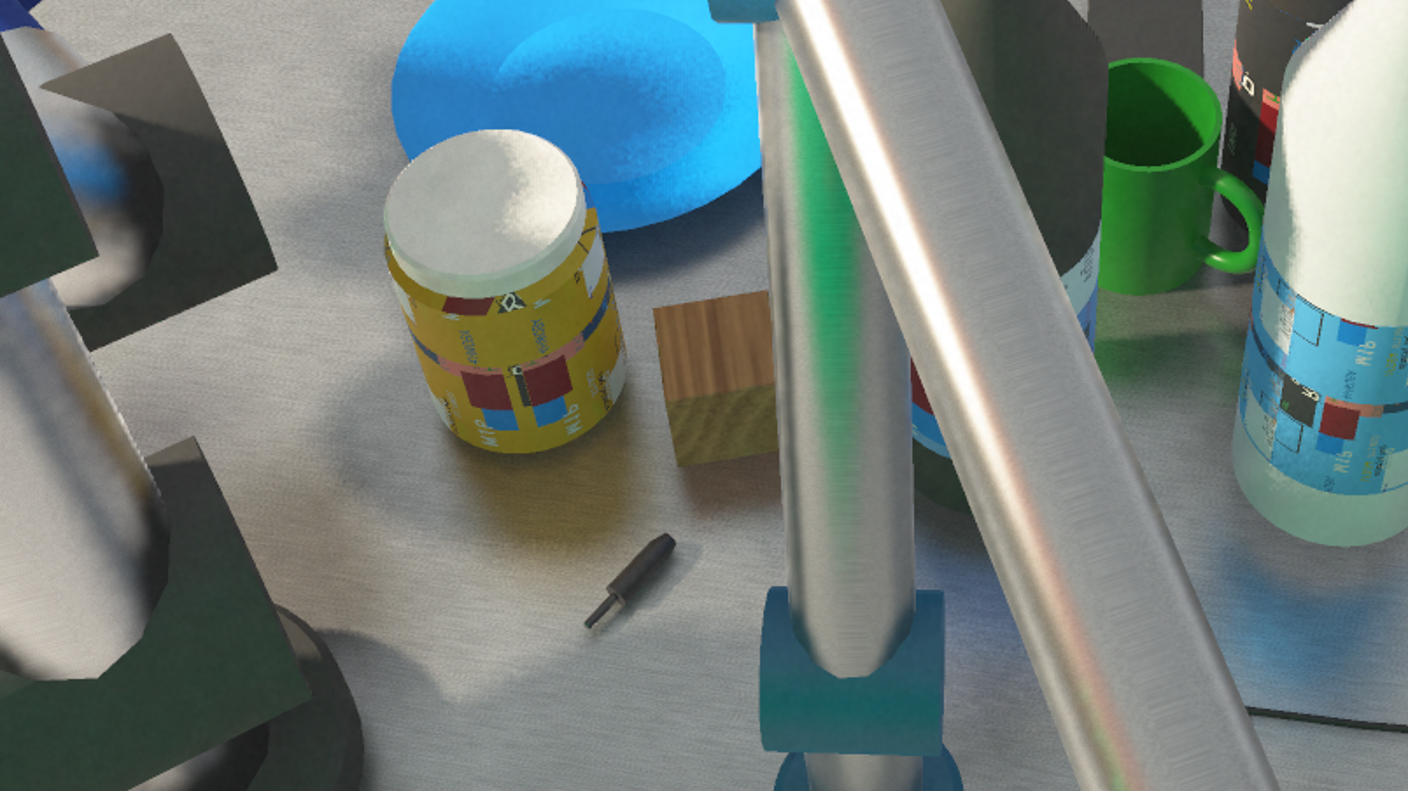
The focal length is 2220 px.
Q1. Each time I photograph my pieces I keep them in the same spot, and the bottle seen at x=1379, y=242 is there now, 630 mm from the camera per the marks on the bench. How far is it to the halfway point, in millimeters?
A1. That comes to 315 mm.

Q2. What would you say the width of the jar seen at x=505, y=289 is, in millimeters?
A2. 68 mm wide.

